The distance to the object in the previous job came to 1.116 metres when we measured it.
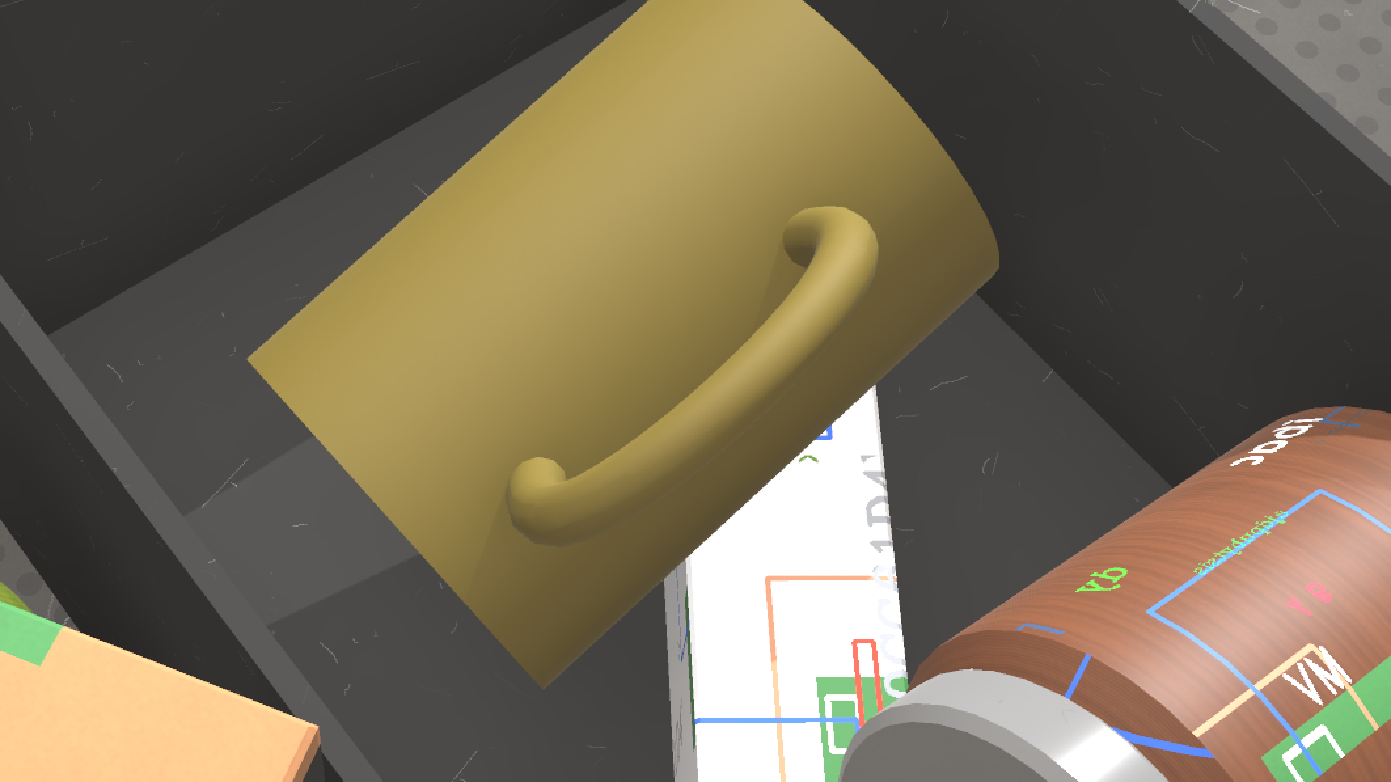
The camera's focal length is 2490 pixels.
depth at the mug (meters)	0.41
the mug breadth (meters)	0.077
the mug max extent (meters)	0.11
